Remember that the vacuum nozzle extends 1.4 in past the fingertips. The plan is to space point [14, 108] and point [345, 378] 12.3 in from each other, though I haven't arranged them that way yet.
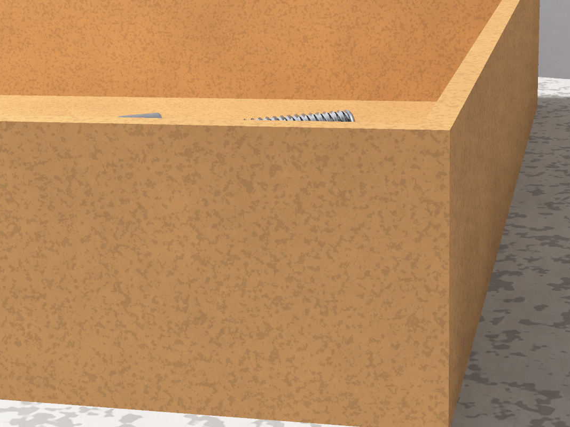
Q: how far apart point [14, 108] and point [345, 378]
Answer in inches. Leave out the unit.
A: 17.2
